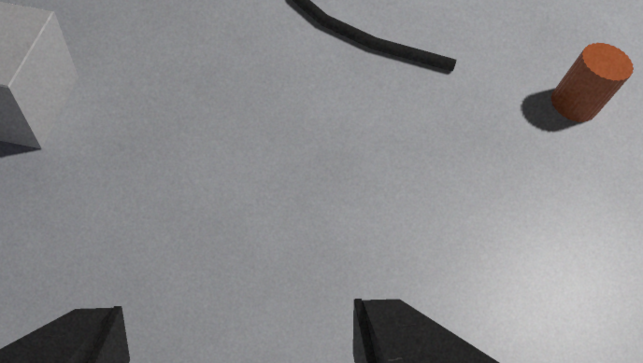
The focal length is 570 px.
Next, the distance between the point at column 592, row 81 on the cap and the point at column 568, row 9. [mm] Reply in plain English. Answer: From the point at column 592, row 81 on the cap to the point at column 568, row 9 it is 86 millimetres.
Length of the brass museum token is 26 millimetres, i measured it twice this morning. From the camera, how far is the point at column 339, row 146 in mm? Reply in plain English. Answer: Seen from the camera, the point at column 339, row 146 lies at a depth of 264 millimetres.
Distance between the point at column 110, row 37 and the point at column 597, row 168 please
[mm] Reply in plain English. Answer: The straight-line distance between the point at column 110, row 37 and the point at column 597, row 168 is 247 millimetres.
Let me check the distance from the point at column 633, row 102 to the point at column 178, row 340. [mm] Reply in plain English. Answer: The vector from the point at column 633, row 102 to the point at column 178, row 340 has a length of 253 millimetres.
